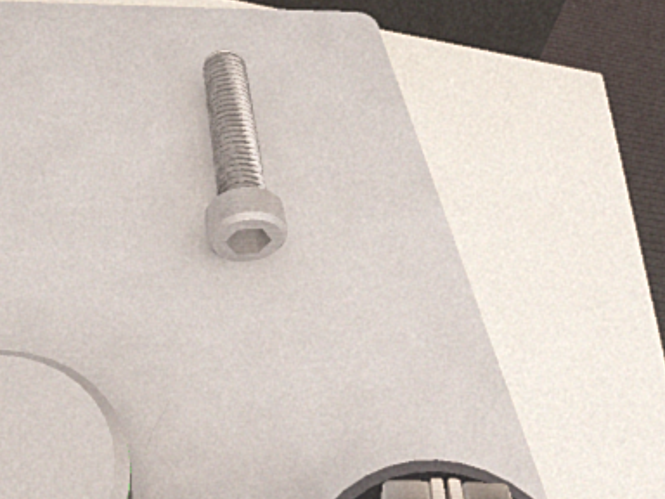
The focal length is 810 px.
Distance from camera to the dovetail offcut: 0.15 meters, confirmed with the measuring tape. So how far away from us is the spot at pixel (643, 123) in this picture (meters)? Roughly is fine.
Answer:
1.52 meters
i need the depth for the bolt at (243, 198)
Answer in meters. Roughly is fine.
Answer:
0.31 meters
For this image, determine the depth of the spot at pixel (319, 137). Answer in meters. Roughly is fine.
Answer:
0.38 meters
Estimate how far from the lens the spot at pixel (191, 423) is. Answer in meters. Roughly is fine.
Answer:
0.29 meters
